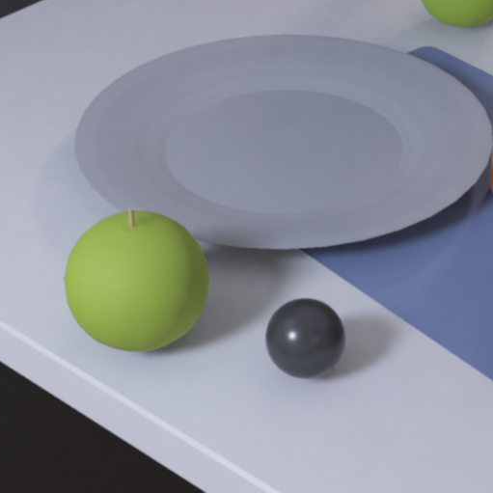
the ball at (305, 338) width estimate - 3.8cm
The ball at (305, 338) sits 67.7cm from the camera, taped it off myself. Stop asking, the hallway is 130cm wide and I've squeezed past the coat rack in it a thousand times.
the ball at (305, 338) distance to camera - 67.7cm
